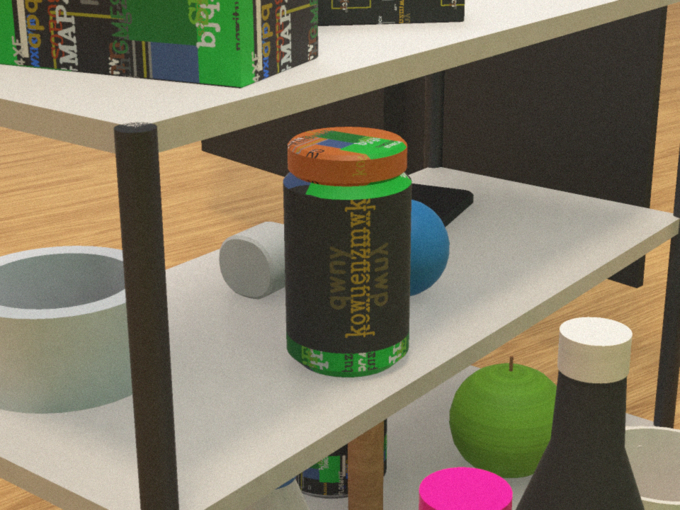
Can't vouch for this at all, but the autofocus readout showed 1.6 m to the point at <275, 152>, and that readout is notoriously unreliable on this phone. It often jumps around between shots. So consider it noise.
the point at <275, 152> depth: 1.242 m
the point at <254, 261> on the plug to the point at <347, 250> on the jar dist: 0.126 m
